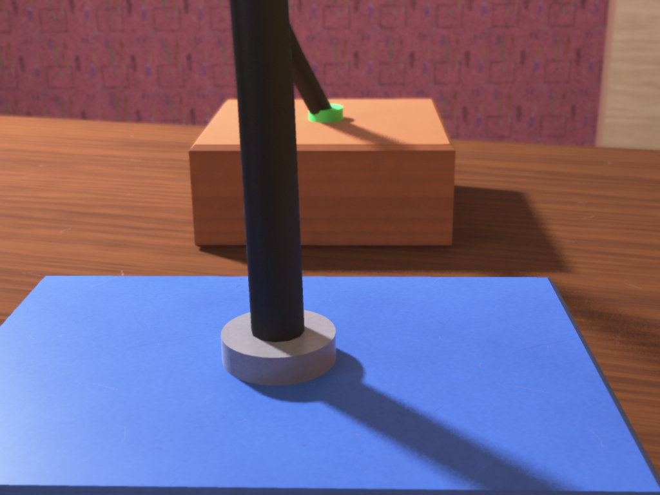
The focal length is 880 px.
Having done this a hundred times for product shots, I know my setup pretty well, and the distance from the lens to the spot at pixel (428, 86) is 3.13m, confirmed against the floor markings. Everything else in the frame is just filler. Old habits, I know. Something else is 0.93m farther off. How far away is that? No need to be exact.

4.06m

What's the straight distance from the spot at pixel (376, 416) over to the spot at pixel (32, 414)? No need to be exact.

0.05m

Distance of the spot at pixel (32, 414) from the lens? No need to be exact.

0.13m

